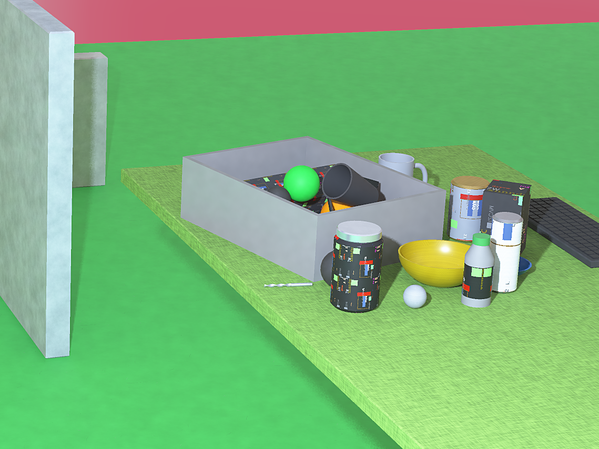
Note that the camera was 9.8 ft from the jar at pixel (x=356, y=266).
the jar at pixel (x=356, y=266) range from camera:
9.8 ft
